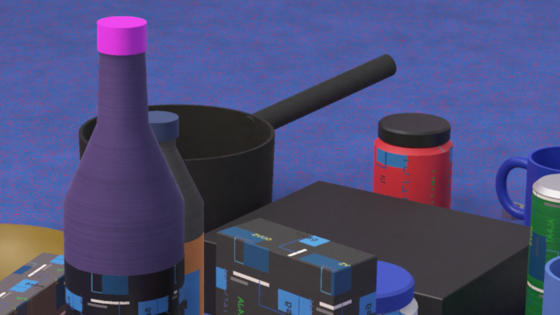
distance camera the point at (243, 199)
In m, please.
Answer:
about 1.633m
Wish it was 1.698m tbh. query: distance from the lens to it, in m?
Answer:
about 1.633m
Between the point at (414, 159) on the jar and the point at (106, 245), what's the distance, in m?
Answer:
about 0.55m
